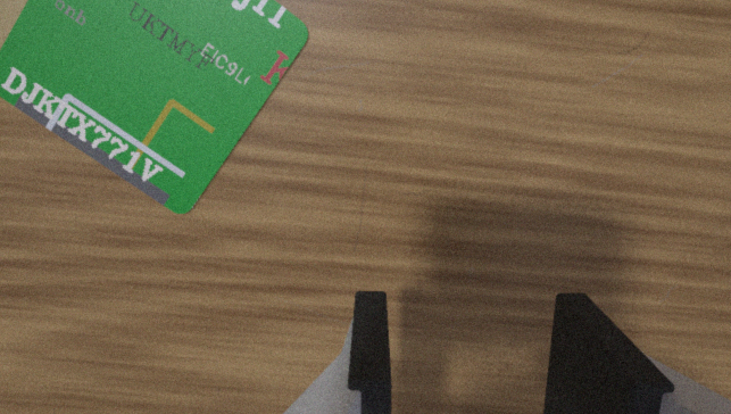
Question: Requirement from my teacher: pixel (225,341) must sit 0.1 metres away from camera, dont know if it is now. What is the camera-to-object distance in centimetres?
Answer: 13cm.

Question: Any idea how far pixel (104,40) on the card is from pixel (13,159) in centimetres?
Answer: 3.6cm.

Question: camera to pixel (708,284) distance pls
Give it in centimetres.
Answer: 12.6cm.

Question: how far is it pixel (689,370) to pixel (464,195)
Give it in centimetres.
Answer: 7.9cm.

